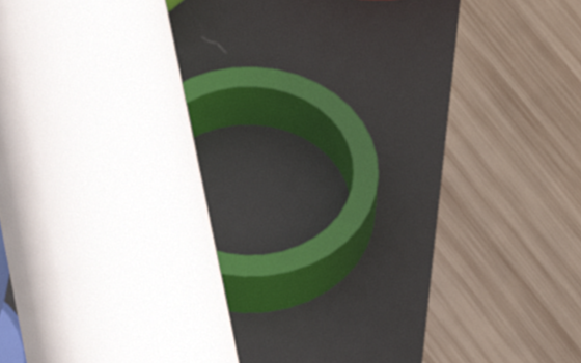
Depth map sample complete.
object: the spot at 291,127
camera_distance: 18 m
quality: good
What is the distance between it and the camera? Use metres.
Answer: About 1.272 m, going by the photo. Is 18 m a typo?
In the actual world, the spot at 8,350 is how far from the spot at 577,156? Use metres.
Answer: Approx. 0.31 m.
